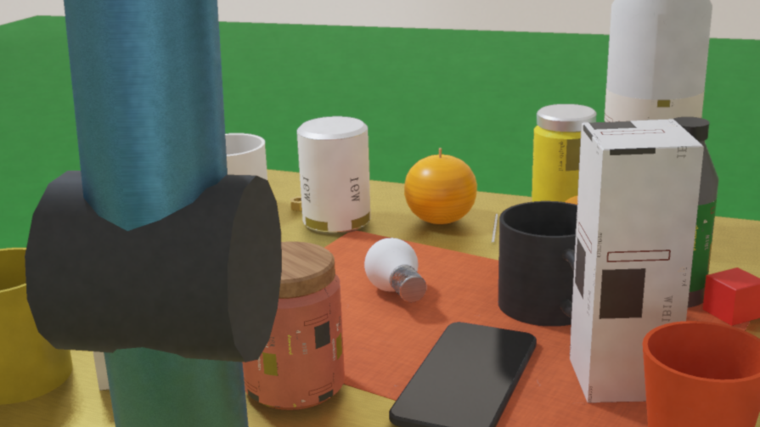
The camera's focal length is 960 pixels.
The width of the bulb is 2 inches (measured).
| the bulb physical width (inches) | 2 |
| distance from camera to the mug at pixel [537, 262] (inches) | 34 |
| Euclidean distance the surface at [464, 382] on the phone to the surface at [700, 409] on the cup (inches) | 8 |
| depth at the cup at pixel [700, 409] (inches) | 25 |
